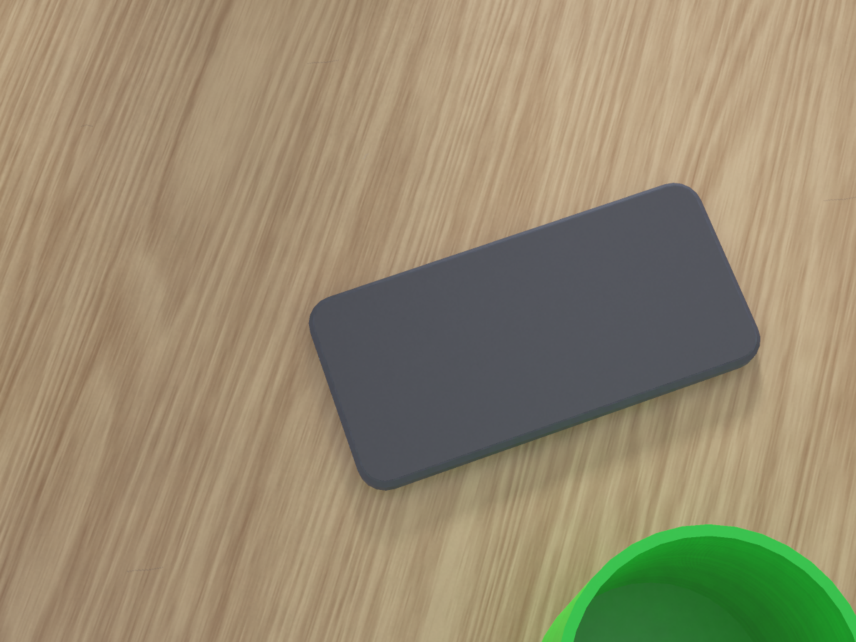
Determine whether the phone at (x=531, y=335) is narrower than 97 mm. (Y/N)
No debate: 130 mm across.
N
